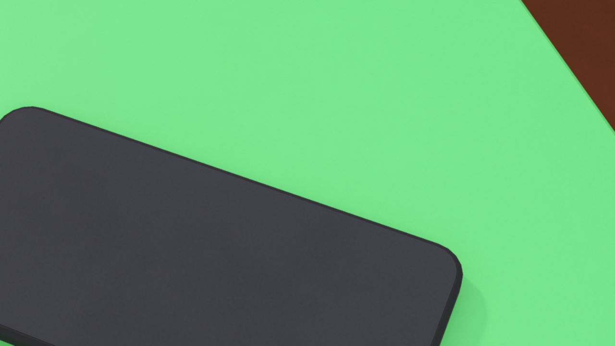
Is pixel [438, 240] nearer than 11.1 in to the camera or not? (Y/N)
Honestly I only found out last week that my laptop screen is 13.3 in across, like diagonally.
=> N
